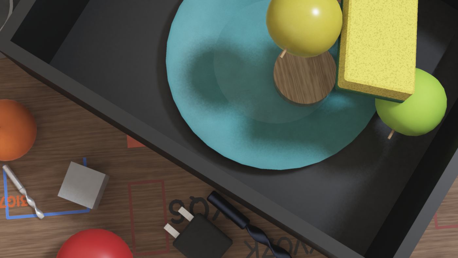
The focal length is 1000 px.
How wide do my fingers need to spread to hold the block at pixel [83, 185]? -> 42 mm.
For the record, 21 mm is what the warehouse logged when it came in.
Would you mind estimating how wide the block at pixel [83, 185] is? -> 21 mm.
